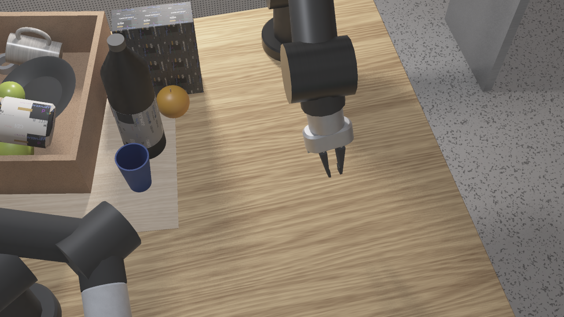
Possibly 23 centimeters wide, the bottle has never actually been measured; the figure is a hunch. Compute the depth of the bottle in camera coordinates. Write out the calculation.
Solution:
Physical size ≈ 8.5 cm
Endpoints: (109, 102), (153, 91)
Apparent size = √((153 − 109)² + (102 − 91)²) = 45 px
Focal length ≈ 640 px
Distance = focal length × physical size ÷ apparent size = 640 × 8.5 ÷ 45 = 120.9 cm
